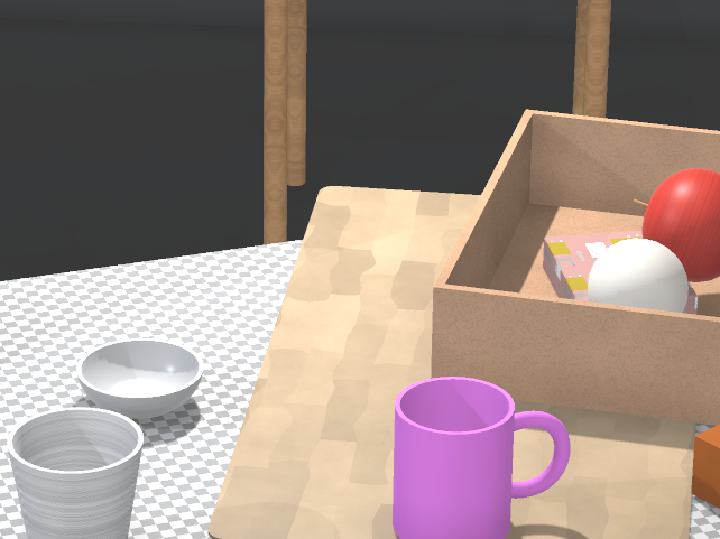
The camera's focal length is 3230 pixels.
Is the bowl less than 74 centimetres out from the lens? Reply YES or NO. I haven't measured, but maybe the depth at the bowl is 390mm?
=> NO.
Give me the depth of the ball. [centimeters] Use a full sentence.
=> The camera sees the ball at a depth of 211 centimetres.
